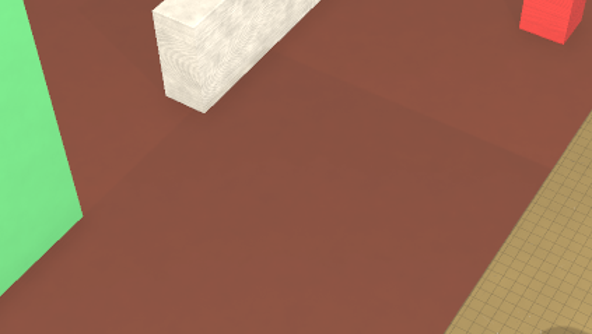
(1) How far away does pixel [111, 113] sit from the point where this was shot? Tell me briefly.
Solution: Somewhere near 2.69 meters.
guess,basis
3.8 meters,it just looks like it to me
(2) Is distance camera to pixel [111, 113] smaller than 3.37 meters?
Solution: yes
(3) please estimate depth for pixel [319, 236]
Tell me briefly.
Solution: Roughly 2.39 meters from the viewpoint.
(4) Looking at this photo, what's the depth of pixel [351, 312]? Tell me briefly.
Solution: The camera is 2.24 meters from pixel [351, 312].
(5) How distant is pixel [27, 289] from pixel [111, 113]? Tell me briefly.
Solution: About 0.58 meters, straight-line.
